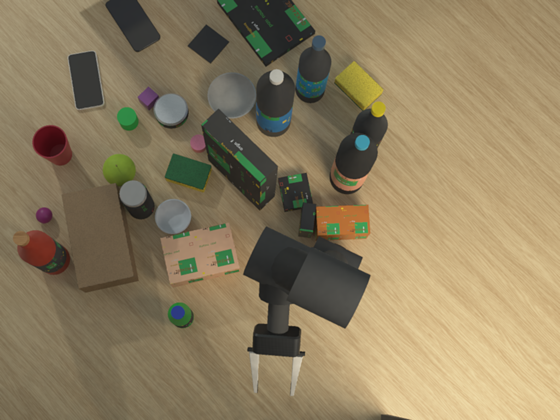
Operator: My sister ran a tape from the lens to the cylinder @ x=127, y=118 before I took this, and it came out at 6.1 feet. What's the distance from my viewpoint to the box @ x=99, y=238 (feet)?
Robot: 5.8
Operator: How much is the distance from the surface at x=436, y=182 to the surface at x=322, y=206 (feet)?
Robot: 0.9
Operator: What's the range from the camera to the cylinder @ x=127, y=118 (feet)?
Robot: 6.1
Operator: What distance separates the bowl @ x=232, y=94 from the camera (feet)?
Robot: 6.3
